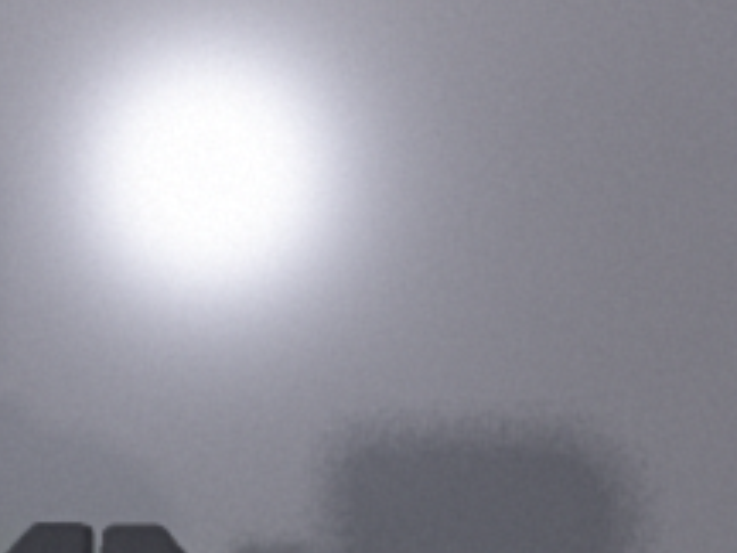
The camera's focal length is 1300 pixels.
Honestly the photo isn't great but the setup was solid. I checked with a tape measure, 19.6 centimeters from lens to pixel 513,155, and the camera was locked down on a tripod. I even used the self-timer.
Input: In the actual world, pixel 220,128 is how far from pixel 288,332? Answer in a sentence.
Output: Between pixel 220,128 and pixel 288,332, the distance is 3.3 centimeters.
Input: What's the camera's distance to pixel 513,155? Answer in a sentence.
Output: The distance between the lens and pixel 513,155 is 19.6 centimeters.
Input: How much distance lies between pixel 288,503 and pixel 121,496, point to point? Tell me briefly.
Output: Straight-line distance, pixel 288,503 to pixel 121,496: 2.6 centimeters.
